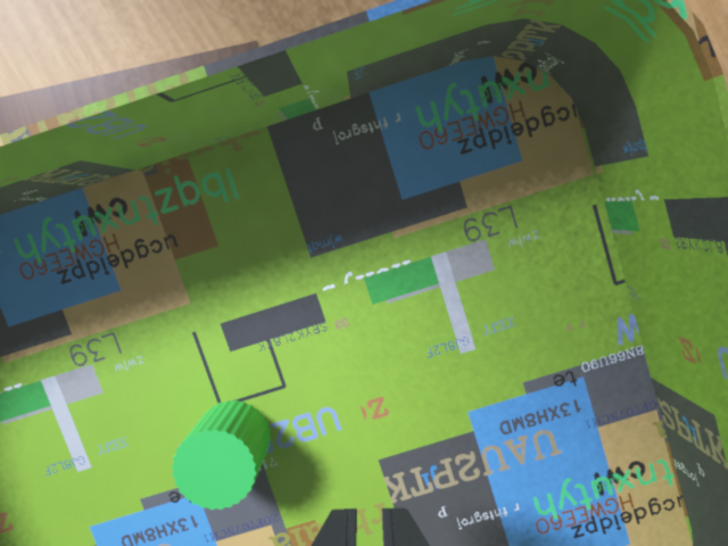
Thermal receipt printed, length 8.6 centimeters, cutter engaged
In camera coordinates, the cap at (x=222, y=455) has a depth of 17 centimeters.
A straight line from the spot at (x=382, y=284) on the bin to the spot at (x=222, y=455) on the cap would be 8 centimeters long.
